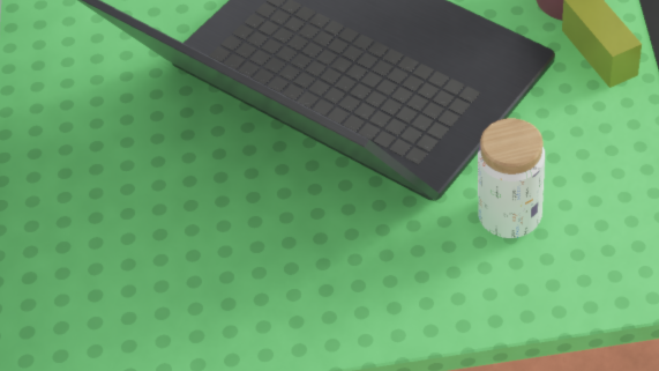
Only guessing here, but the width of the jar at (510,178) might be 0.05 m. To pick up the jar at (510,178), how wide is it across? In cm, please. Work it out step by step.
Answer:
Distance from the camera ≈ 135.7 cm
Endpoints: (478, 178), (543, 178)
Size in pixels = 543 − 478 = 65 px
Focal length ≈ 1490 px
Physical size = distance from the camera × size in pixels ÷ focal length = 135.7 × 65 ÷ 1490 = 5.9 cm
